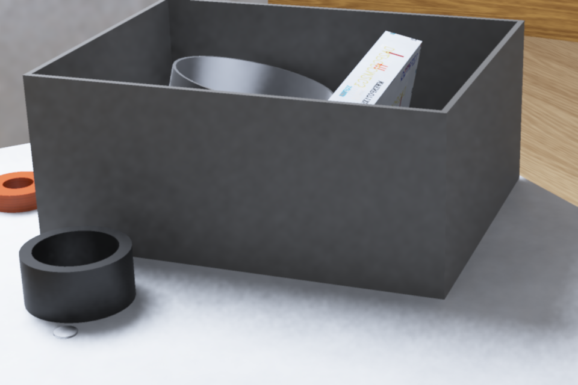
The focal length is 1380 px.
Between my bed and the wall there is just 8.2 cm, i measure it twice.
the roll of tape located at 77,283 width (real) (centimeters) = 9.6
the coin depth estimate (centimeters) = 115.5
